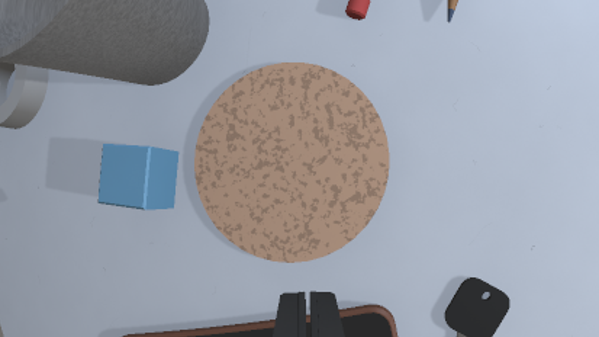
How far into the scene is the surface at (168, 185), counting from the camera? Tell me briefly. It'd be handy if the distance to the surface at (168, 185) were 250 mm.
The surface at (168, 185) is at a depth of 195 mm.
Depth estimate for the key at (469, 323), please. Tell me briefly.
The camera depth at the key at (469, 323) is 166 mm.
